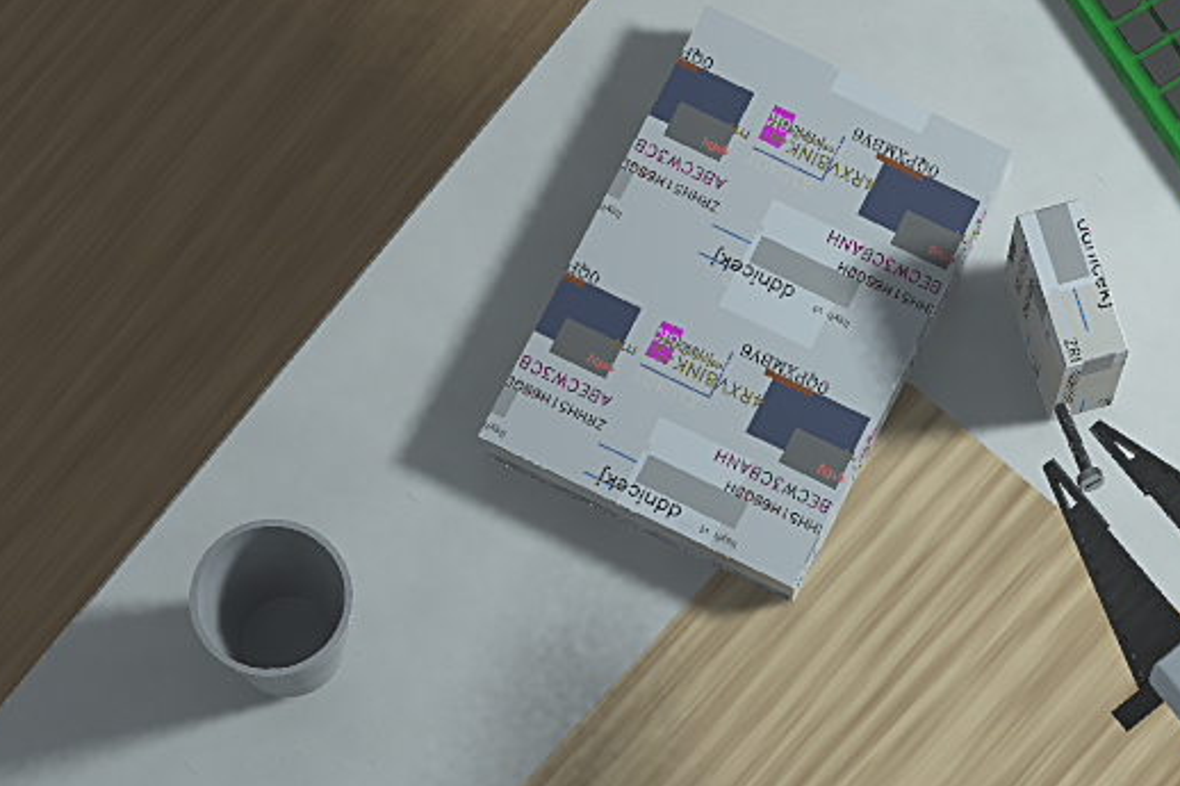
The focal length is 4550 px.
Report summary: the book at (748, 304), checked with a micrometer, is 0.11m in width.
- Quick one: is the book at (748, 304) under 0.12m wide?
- yes
